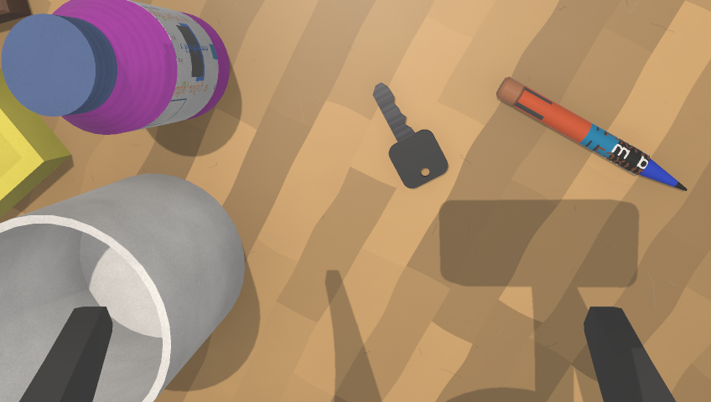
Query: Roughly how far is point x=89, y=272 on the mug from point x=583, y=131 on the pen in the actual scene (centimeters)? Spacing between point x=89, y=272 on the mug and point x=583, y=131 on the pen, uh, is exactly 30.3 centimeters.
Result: The distance from point x=89, y=272 on the mug to point x=583, y=131 on the pen is 30.3 centimeters.
